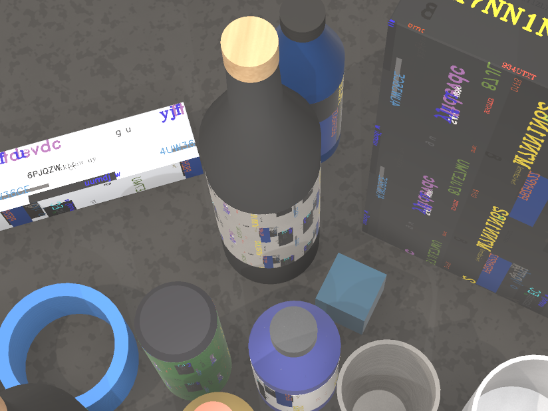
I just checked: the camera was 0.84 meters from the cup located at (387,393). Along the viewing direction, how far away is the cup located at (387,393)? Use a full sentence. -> Relative to the camera, the cup located at (387,393) sits at a depth of 0.84 meters.
